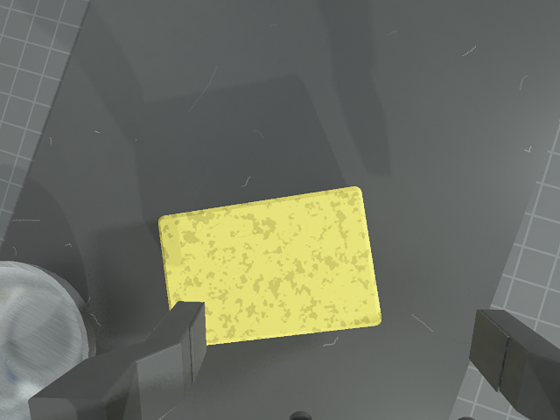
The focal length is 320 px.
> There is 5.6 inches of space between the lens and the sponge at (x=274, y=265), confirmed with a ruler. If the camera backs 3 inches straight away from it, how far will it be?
8.6 inches
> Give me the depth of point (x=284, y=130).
Roughly 7 inches
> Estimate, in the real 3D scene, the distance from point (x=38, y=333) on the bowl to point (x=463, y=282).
Roughly 9.3 inches
